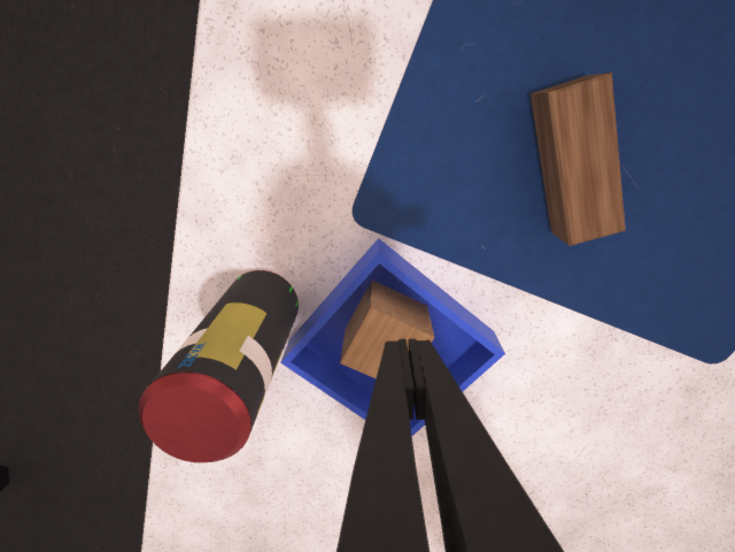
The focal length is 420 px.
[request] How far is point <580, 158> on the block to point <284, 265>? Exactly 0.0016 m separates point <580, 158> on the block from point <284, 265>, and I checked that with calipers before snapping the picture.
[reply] About 0.204 m, going by the photo. Is 0.0016 m a typo?
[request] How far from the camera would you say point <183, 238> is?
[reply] 0.301 m.
